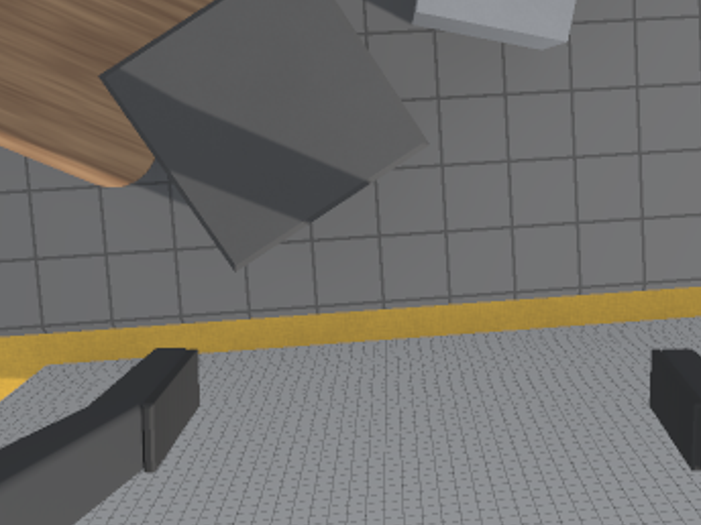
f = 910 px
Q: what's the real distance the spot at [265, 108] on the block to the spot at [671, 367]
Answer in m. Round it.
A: 0.1 m
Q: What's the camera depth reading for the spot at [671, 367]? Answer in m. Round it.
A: 0.15 m
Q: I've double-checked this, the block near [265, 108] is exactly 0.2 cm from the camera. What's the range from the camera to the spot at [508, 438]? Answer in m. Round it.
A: 0.84 m
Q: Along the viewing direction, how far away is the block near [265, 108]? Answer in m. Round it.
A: It looks closer to 0.2 m, so I'd double-check that 0.2 cm.
